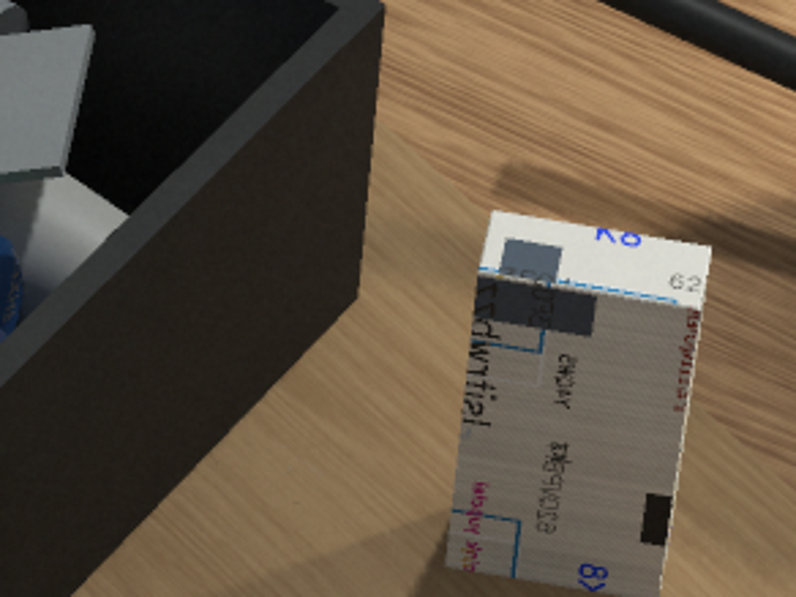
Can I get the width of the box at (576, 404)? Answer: 9 centimetres.
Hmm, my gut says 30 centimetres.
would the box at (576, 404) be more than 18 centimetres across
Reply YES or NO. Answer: NO.
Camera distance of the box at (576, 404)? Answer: 289 centimetres.
